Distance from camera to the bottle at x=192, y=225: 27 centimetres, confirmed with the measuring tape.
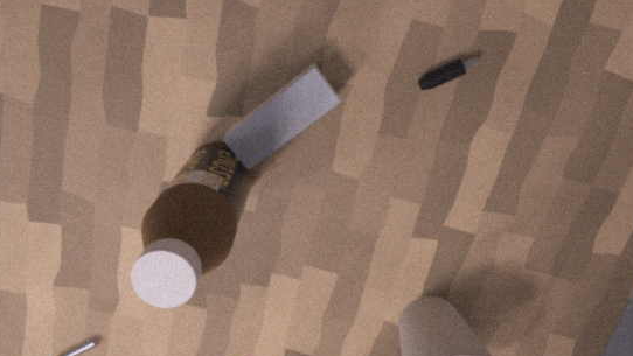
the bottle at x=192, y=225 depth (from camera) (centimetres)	27
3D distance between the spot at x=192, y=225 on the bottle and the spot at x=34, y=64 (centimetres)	22
